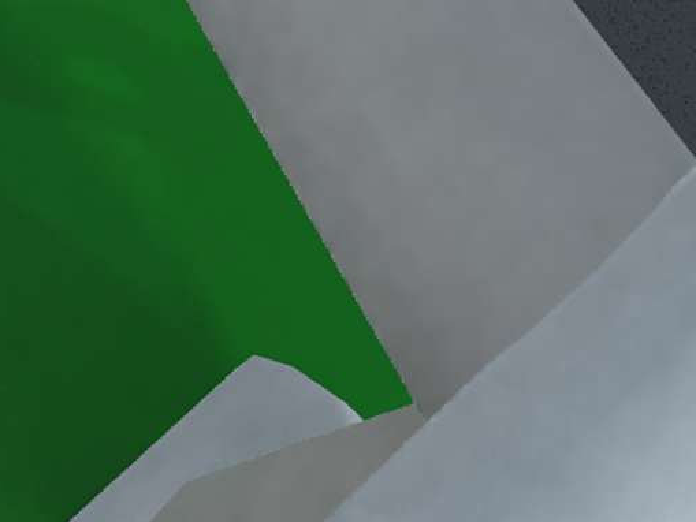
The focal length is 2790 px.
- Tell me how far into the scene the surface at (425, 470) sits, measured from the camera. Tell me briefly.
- About 475 millimetres.
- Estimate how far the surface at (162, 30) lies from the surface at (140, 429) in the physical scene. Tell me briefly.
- It comes to 153 millimetres.
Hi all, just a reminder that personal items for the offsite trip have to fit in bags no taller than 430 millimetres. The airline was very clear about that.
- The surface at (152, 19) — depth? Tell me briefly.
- 1008 millimetres or so.
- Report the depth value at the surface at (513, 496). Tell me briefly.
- 461 millimetres or so.
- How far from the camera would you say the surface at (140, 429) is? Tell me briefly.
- Maybe 948 millimetres.
